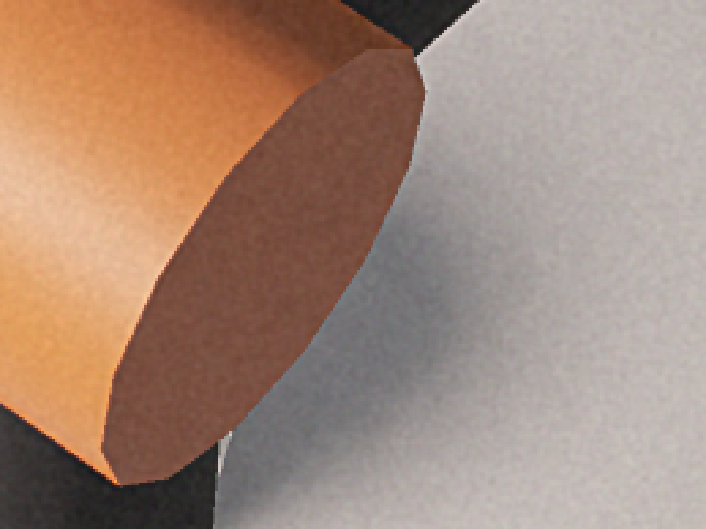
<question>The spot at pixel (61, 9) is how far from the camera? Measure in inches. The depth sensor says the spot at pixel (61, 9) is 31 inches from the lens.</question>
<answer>31 inches</answer>
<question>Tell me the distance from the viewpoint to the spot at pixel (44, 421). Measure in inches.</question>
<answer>about 31.6 inches</answer>
